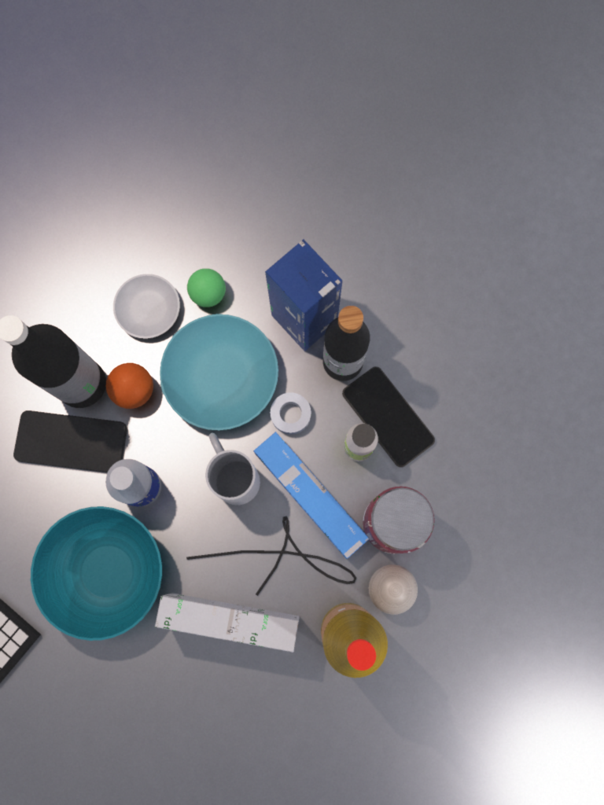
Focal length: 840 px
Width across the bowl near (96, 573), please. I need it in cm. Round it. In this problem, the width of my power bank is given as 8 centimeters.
17
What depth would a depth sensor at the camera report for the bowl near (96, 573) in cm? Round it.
119
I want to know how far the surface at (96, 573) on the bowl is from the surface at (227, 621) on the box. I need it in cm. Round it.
22
